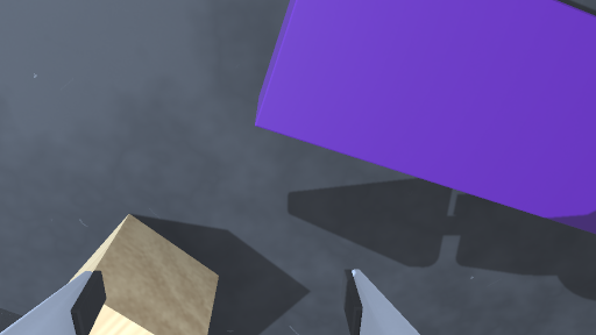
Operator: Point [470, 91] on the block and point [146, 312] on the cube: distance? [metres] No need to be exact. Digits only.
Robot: 0.12
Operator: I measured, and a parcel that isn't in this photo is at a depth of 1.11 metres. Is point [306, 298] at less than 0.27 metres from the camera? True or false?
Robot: true
